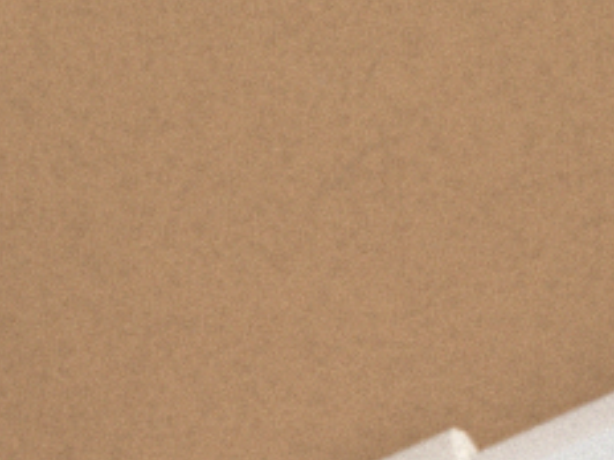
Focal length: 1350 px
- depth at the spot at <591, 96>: 9.7 centimetres
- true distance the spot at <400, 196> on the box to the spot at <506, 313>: 1.2 centimetres
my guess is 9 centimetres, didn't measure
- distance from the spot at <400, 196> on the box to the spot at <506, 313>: 1.2 centimetres
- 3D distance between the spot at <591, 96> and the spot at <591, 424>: 2.4 centimetres
